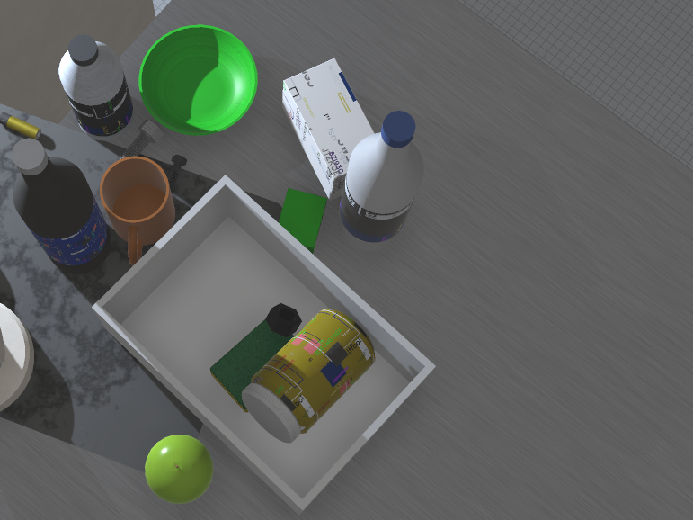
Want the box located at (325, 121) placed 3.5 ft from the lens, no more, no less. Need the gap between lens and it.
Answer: 4.3 ft
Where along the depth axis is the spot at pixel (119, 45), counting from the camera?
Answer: 7.4 ft
